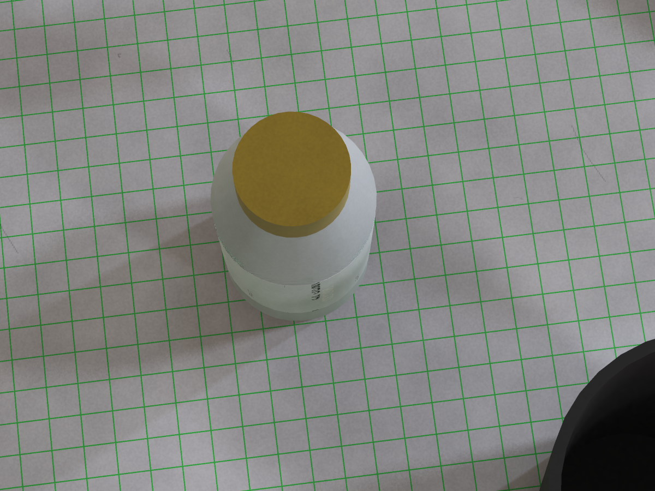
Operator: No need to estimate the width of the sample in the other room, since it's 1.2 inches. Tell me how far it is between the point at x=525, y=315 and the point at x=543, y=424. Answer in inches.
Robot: It's about 1.3 inches.
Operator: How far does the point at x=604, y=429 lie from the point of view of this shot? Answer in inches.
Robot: It's roughly 18.3 inches from the lens.
